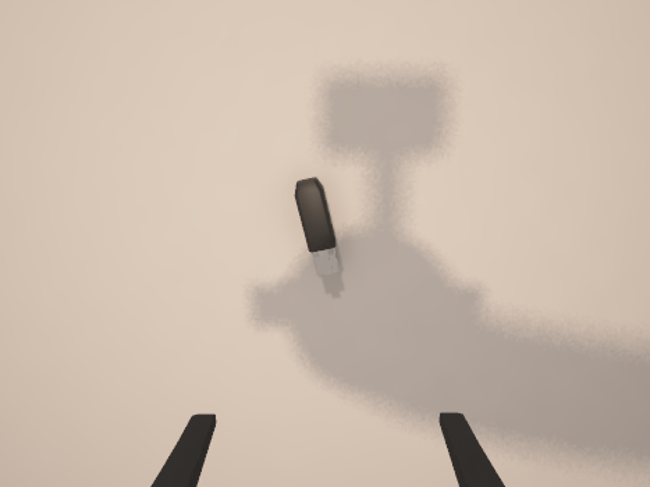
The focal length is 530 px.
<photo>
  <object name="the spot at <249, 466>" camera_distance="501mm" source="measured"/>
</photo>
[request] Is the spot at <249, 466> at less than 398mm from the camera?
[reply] no
